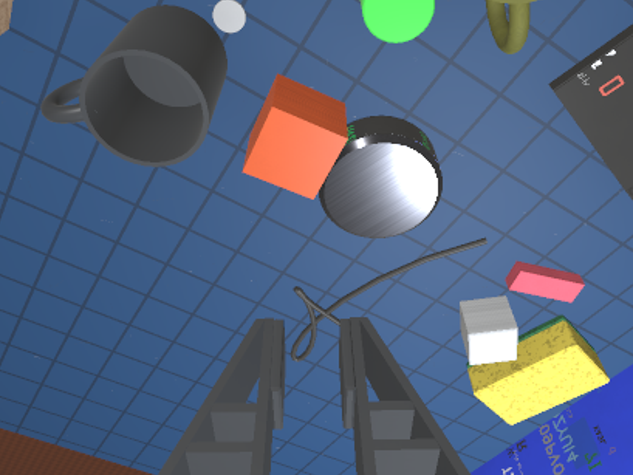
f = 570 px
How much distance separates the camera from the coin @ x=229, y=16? That's 34.3 centimetres.
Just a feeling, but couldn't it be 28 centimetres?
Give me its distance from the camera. Estimated at 34.3 centimetres.
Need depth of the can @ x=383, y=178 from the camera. 37.6 centimetres or so.
